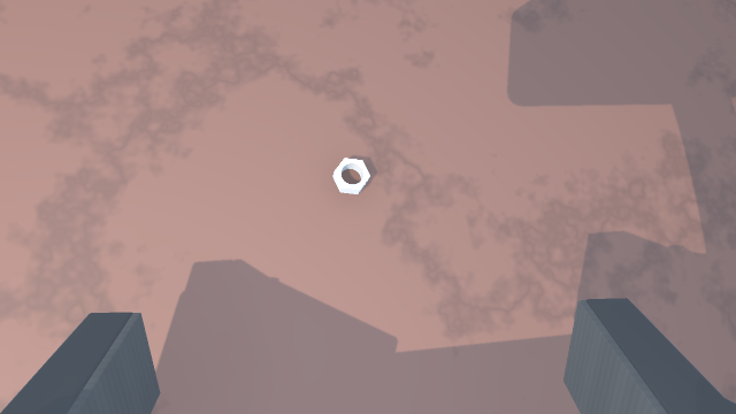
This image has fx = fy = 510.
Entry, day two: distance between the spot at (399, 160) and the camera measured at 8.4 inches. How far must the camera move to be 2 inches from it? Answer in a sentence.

That comes to 6.4 inches.

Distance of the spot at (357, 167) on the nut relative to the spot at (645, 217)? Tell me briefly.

5.1 inches

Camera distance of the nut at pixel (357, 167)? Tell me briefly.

8.1 inches.

